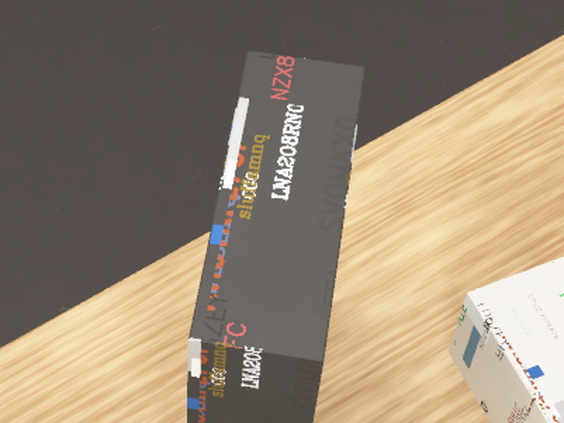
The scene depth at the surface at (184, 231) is 173.4cm.
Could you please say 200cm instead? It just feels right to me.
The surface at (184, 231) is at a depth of 173.4cm.
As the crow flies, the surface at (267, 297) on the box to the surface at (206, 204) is 113.8cm.
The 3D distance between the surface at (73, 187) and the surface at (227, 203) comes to 113.3cm.
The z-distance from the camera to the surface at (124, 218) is 173.9cm.
